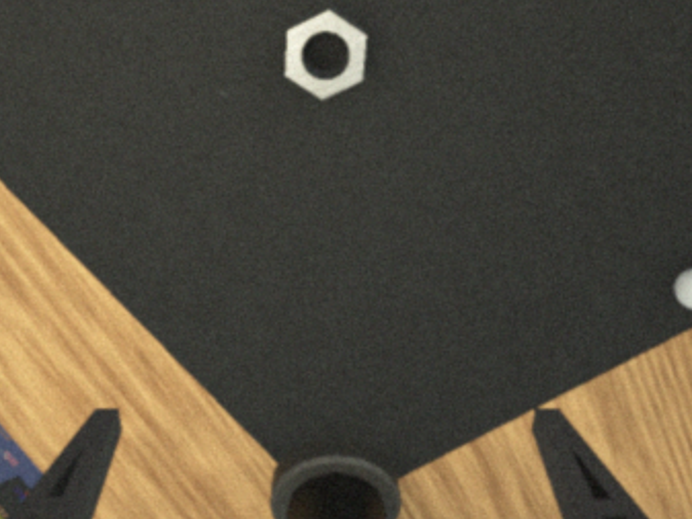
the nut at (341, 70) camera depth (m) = 0.369
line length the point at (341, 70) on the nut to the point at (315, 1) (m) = 0.038
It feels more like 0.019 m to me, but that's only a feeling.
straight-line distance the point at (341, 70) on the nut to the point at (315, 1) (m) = 0.038
